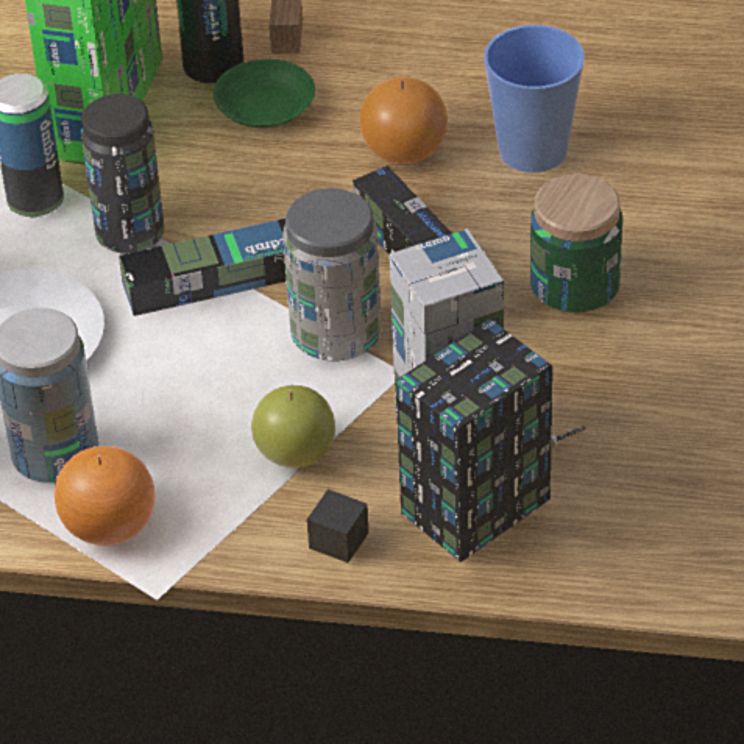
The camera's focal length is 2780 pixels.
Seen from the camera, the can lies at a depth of 2.49 m.
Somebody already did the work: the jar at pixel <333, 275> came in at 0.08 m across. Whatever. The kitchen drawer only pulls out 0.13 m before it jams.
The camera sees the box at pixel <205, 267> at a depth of 2.52 m.
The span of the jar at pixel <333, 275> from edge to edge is 0.08 m.
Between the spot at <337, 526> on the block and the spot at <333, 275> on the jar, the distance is 0.23 m.
